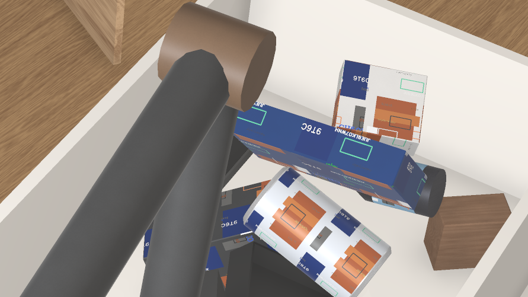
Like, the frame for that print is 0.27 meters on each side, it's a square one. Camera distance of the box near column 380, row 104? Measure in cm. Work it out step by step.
True span: about 8.6 cm
Opposite edges: (335, 99), (422, 116)
Apparent span = sqrt((422 - 335)^2 + (116 - 99)^2) = 89 px
Focal length: about 1950 px
Distance = focal length * true span / apparent span = 1950 * 8.6 / 89 = 188.4 cm
